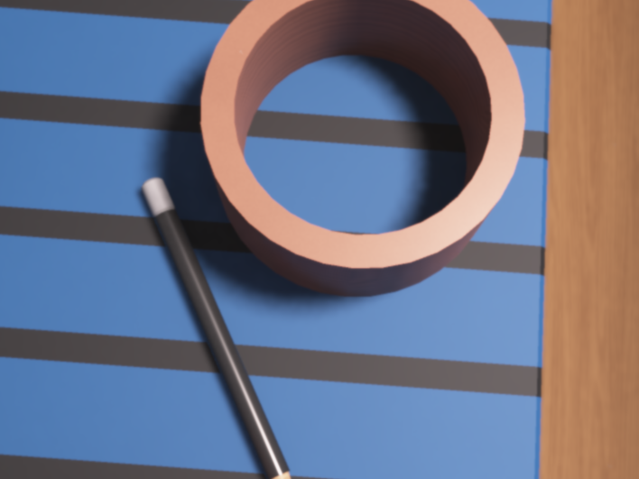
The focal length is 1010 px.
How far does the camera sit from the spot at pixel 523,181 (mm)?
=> 343
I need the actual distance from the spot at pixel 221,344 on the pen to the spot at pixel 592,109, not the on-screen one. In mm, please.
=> 764
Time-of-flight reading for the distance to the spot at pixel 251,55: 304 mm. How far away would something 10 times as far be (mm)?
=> 3040
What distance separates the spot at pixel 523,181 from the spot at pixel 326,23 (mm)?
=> 85
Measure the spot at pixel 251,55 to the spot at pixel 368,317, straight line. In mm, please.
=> 93
